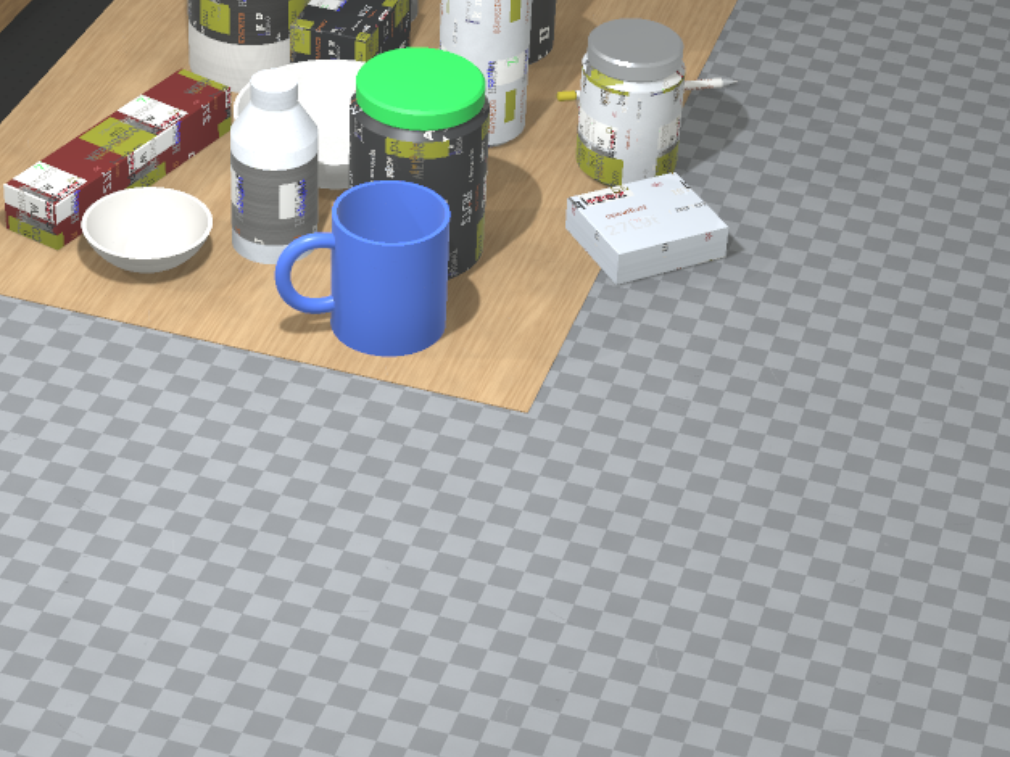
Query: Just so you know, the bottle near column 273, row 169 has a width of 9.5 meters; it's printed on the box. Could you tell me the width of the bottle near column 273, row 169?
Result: It looks closer to 0.06 meters, so I'd double-check that 9.5 meters.
